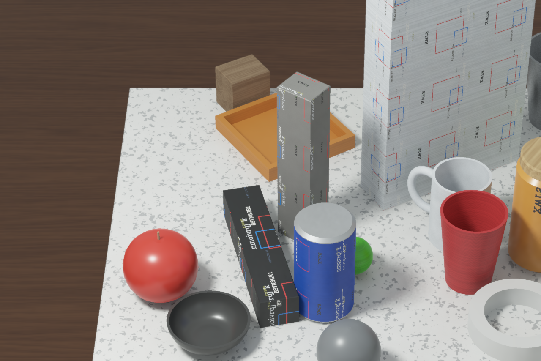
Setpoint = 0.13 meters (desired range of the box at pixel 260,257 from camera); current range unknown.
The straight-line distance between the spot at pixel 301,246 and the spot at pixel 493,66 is 0.34 meters.
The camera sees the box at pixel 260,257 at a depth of 1.84 meters.
